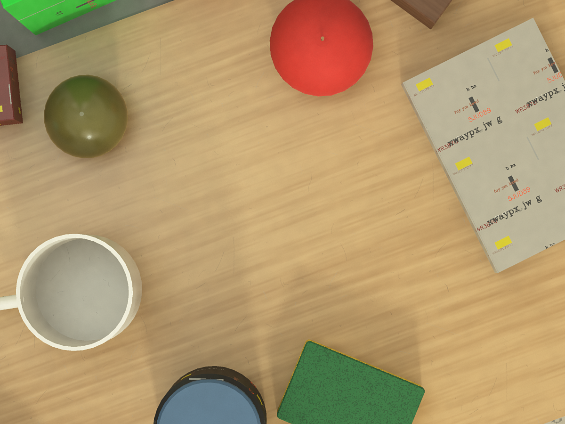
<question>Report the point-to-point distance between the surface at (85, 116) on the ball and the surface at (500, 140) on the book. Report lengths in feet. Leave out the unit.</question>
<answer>1.1</answer>
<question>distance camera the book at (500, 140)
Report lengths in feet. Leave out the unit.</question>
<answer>5.2</answer>
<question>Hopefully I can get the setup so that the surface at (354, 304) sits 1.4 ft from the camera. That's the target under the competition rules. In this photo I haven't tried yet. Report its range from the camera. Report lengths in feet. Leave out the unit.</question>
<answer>5.3</answer>
